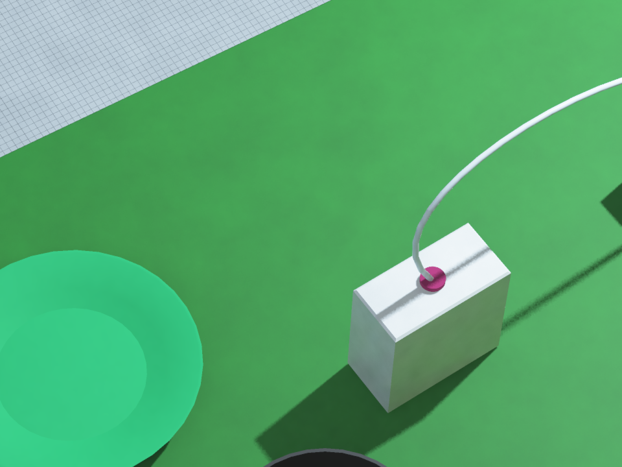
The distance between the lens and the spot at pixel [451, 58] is 8.2 ft.
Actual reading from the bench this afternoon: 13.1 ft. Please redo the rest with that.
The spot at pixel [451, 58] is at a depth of 13.1 ft.
